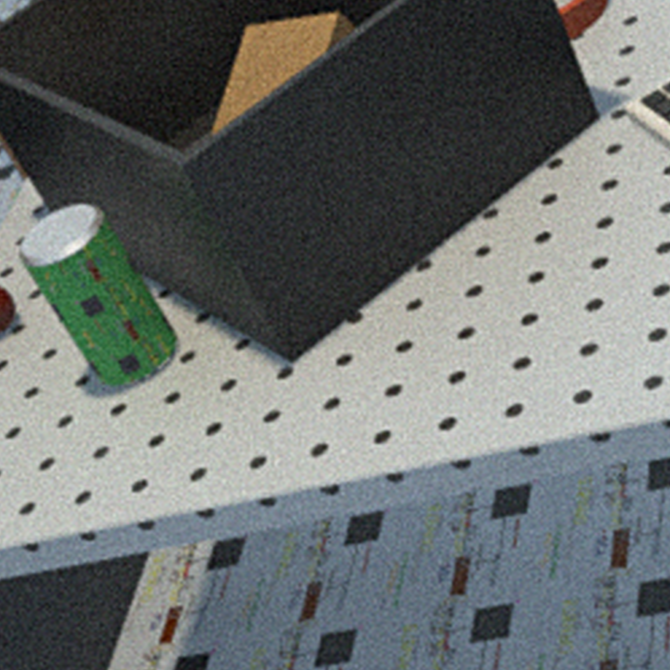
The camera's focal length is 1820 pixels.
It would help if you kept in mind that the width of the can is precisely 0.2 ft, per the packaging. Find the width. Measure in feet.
0.2 ft wide.
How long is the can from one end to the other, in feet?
0.4 ft.
